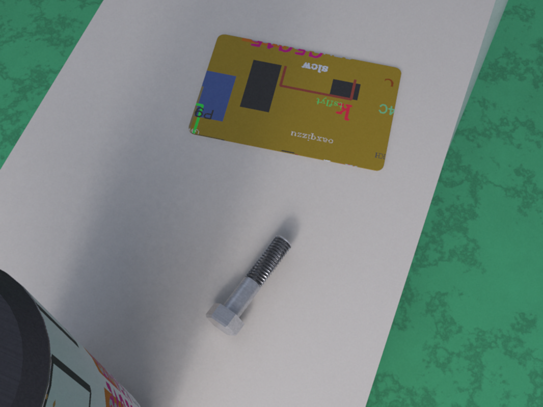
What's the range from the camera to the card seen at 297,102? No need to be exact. About 33 cm.
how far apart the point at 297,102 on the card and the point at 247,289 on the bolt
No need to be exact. About 9 cm.
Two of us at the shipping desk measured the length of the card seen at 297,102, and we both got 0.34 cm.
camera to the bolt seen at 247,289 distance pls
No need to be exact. About 29 cm.
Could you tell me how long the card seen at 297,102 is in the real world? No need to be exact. That 0.34 cm doesn't fit this picture. I'd estimate 9 cm.
